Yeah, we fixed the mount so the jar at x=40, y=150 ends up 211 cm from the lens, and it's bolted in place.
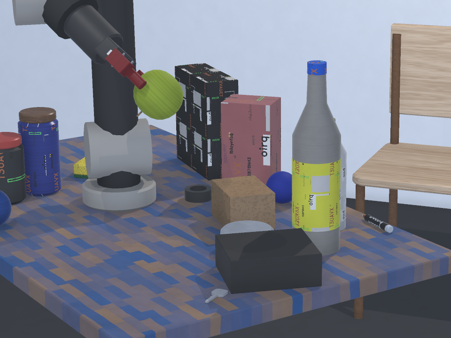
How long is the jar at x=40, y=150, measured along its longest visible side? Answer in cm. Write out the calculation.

Depth = 211.0 cm (your figure)
Edge pixels: (37, 107), (41, 195)
Span in pixels = sqrt((41 - 37)**2 + (195 - 107)**2) = 88 px
Focal length ~ 1350 px
Physical span = depth * span in pixels / focal length = 211.0 * 88 / 1350 = 13.8 cm
